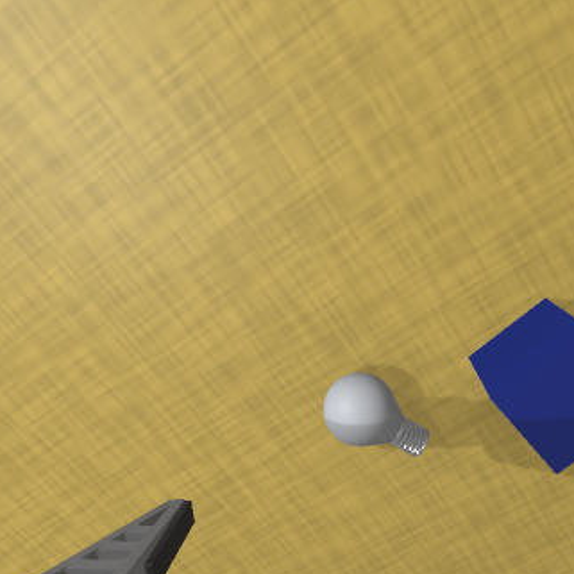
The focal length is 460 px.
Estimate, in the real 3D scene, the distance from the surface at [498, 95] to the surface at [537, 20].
24 millimetres.
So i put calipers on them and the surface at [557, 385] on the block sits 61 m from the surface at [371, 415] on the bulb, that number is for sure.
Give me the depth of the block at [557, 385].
128 millimetres.
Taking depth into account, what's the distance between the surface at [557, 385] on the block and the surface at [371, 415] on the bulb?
That 61 m doesn't fit this picture. I'd estimate 61 millimetres.
